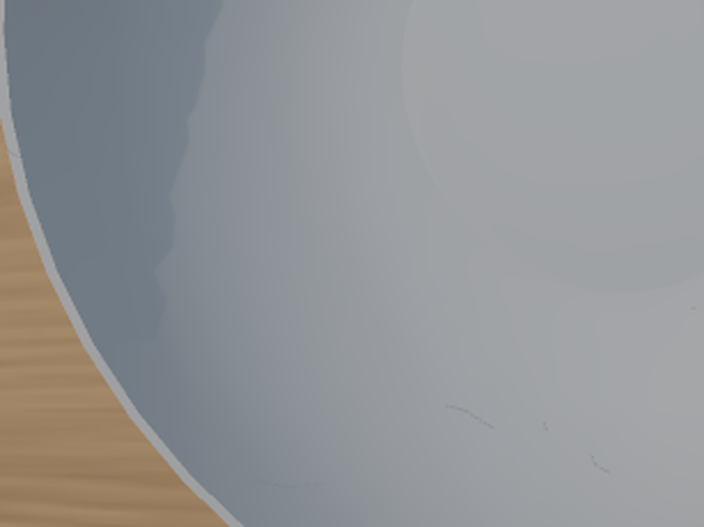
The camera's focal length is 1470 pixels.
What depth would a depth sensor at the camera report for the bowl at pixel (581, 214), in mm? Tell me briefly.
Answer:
Its depth is about 281 millimetres.
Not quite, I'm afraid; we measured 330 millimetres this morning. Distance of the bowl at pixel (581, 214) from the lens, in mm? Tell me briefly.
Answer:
That's given as 330 millimetres.
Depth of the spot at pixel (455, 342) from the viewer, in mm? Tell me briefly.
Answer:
It's 354 millimetres away.
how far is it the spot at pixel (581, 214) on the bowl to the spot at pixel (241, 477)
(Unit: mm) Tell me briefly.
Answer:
I get 100 millimetres.
